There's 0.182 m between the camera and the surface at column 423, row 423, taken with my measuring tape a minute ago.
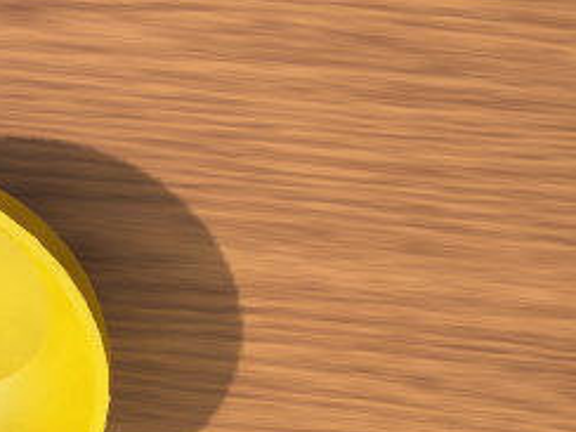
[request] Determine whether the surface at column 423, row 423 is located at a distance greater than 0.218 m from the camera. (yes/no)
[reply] No.
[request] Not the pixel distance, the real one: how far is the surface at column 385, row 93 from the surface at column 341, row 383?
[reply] 0.063 m.
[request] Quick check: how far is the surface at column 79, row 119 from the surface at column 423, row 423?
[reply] 0.096 m.
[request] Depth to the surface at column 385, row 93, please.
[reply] 0.153 m.
